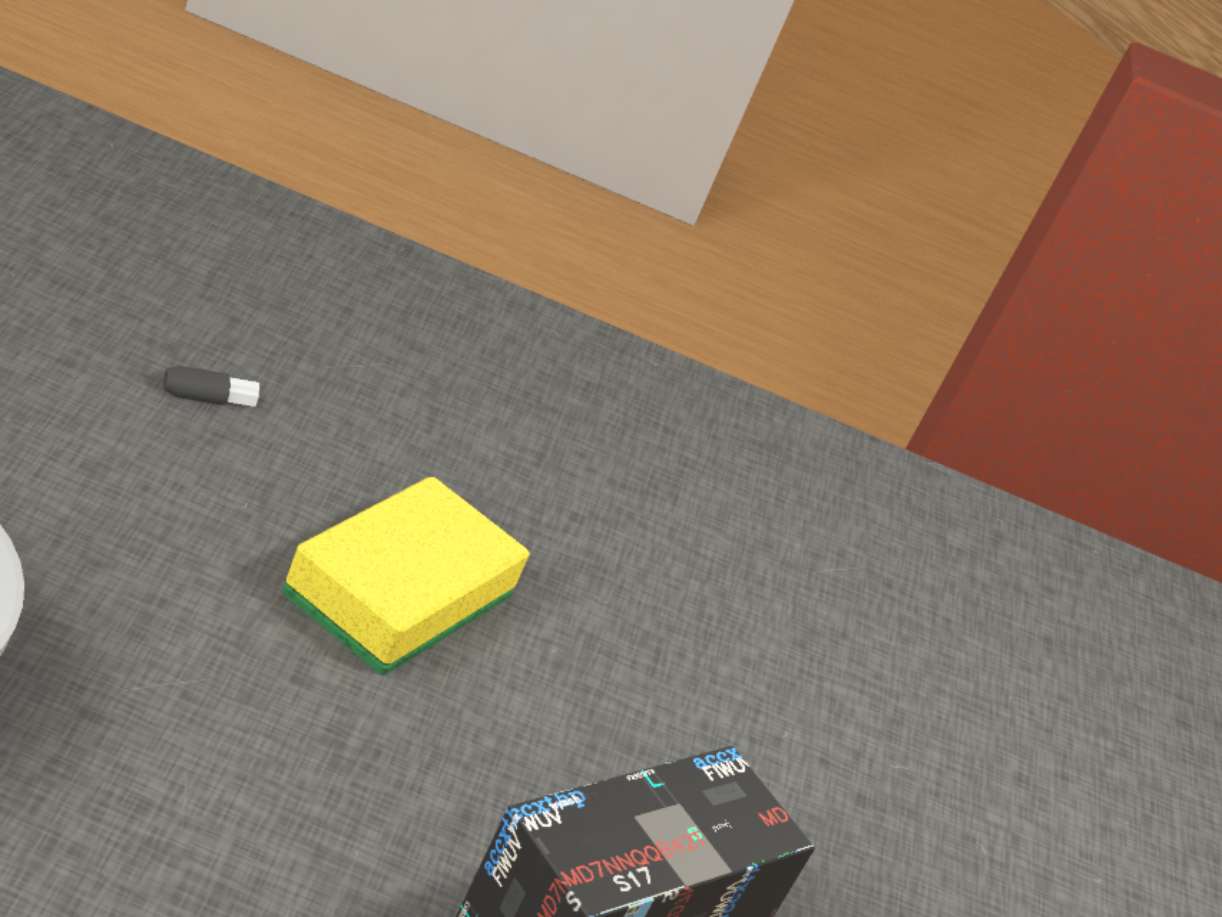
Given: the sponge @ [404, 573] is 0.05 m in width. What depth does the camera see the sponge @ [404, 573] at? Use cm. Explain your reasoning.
Physical span = 5.0 cm (your figure)
Edge pixels: (367, 510), (446, 637)
Span in the image = sqrt((446 - 367)^2 + (637 - 510)^2) = 150 px
Focal length ≈ 2090 px
Depth = focal length * physical span / span in the image = 2090 * 5.0 / 150 = 69.7 cm
